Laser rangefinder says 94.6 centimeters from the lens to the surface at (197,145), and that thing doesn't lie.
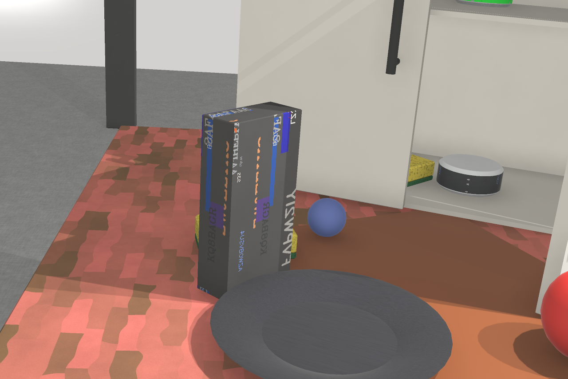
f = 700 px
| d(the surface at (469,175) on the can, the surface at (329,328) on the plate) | 35 centimeters. |
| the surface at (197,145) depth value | 94.6 centimeters. |
